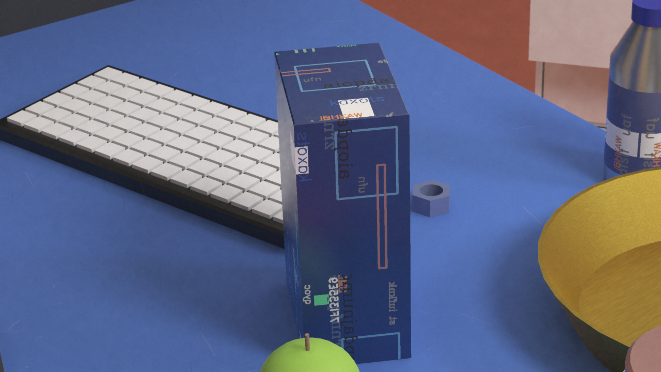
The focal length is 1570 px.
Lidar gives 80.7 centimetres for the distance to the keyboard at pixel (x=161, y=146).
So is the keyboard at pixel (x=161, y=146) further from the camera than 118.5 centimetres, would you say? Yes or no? no
